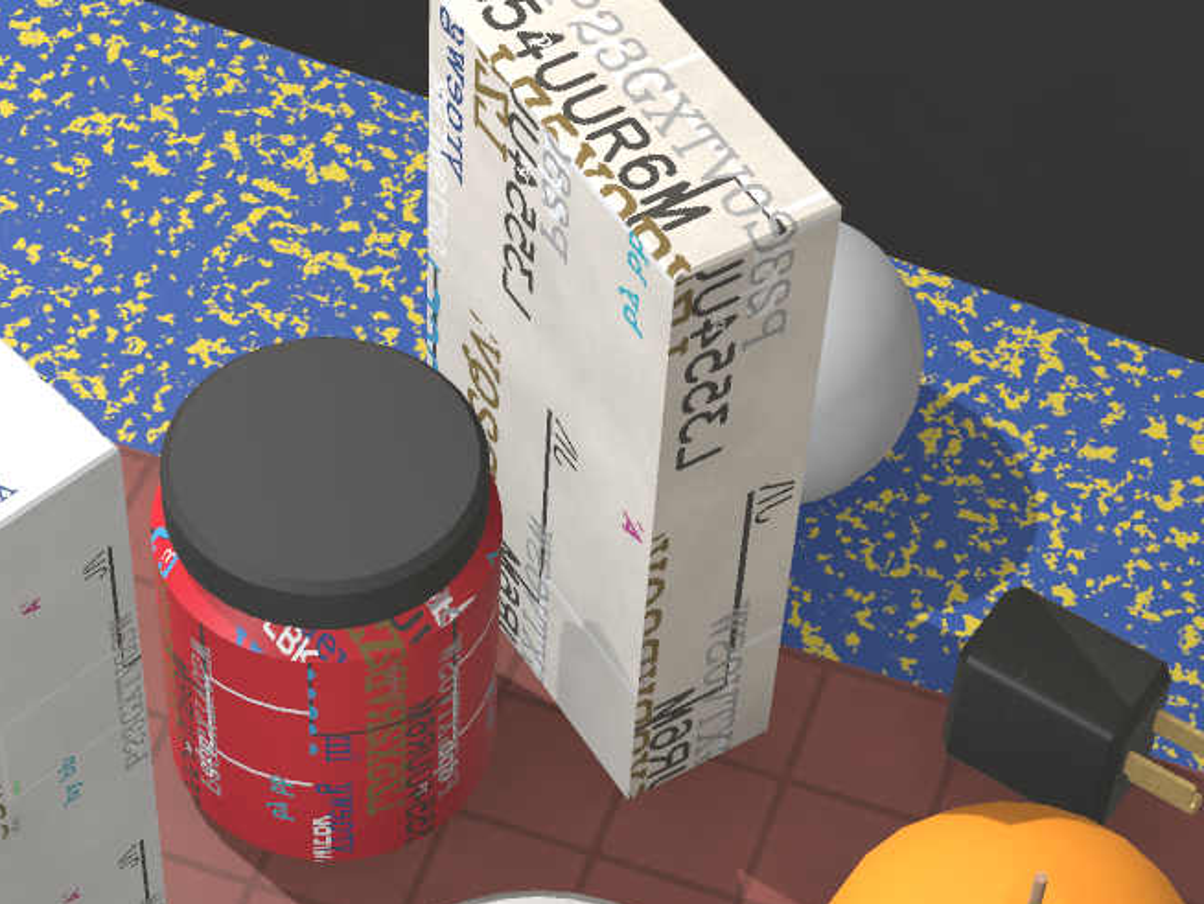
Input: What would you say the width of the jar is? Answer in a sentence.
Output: The width across the jar works out to 6.7 cm.
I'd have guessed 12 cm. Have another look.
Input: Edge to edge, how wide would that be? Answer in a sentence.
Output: The width of the jar is 6.7 cm.
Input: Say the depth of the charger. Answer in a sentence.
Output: Along the camera's viewing axis, the charger is 73.2 cm out.
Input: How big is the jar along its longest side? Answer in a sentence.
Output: The overall length of the jar works out to 11 cm.
